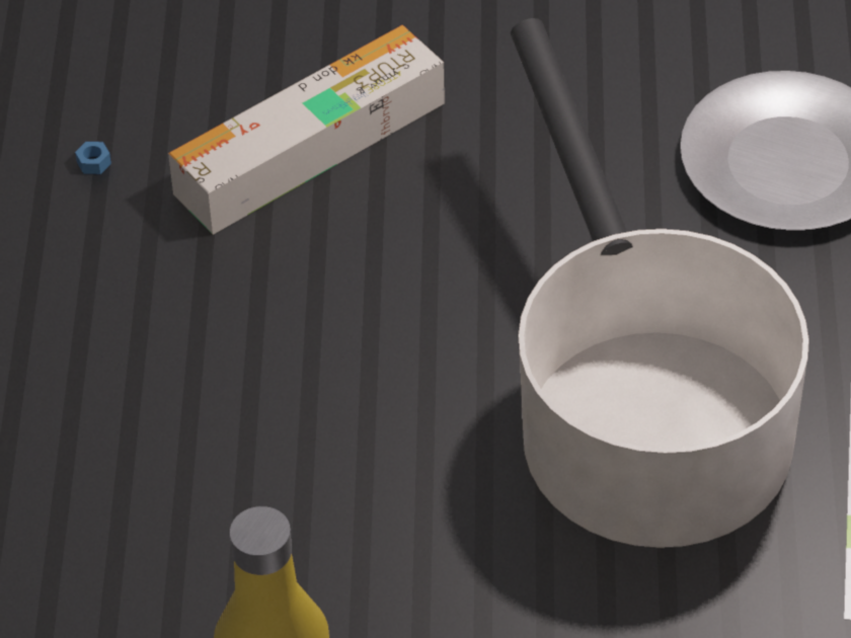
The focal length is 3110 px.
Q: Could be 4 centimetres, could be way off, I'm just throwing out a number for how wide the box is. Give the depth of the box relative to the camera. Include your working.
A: Actual size ≈ 5.8 cm
Edges: (286, 89), (330, 167)
Apparent size = √((330 − 286)² + (167 − 89)²) = 90 px
Depth = focal length × actual size / apparent size = 3110 × 5.8 / 90 = 200.4 cm
